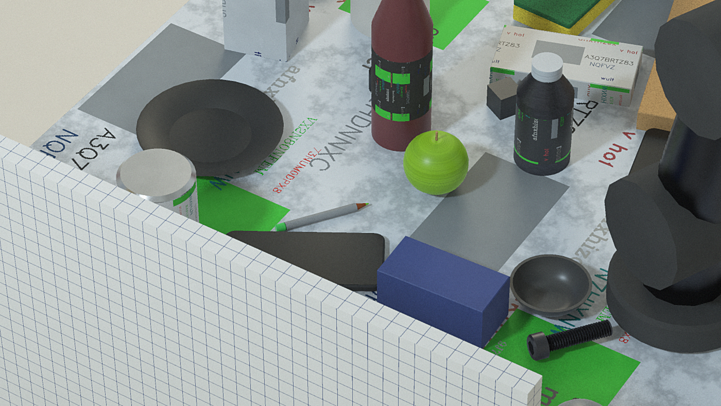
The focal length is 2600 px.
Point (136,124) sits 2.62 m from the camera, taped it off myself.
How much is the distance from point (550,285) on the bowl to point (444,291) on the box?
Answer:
It comes to 0.13 m.
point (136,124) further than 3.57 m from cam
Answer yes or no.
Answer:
No.
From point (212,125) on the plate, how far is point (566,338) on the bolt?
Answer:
I get 0.46 m.
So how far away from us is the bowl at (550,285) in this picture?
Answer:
2.44 m from the camera.
